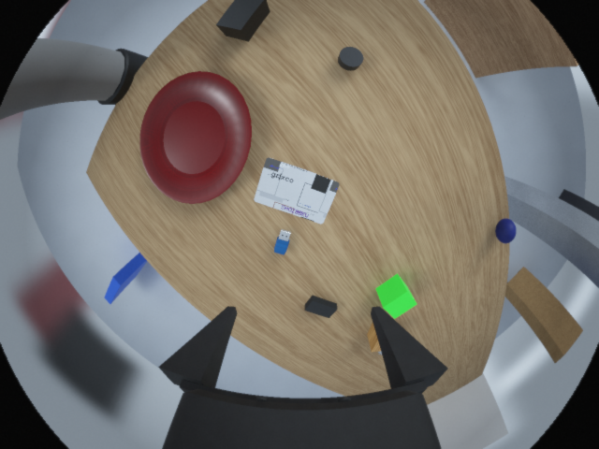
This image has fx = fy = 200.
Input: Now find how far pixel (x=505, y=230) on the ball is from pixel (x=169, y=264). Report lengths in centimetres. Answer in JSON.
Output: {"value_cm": 55.1}
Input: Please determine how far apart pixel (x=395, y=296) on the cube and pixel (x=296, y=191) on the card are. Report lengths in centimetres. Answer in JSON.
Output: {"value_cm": 19.2}
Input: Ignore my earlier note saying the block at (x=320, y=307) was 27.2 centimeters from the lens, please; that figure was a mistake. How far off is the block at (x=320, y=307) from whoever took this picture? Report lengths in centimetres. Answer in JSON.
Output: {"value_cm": 27.9}
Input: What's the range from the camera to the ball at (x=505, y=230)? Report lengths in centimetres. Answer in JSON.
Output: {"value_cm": 19.8}
